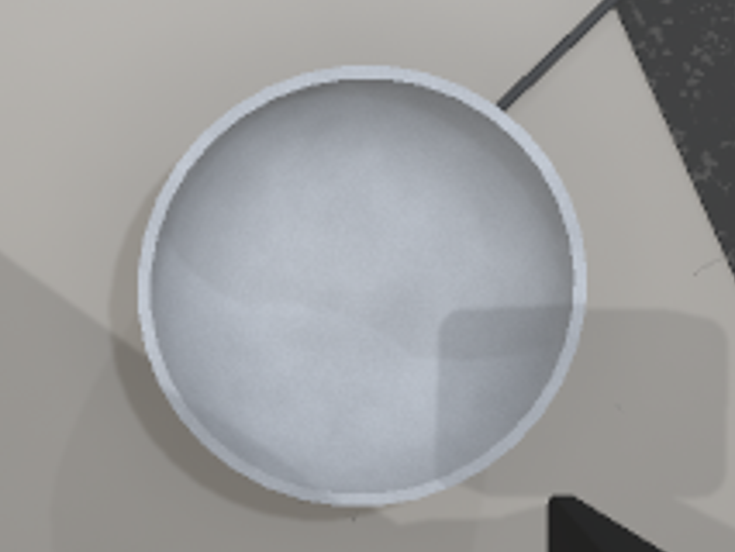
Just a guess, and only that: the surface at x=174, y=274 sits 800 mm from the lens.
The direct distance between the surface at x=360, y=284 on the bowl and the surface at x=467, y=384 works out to 37 mm.
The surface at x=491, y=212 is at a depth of 362 mm.
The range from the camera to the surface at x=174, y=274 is 347 mm.
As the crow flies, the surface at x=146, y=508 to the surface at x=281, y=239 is 82 mm.
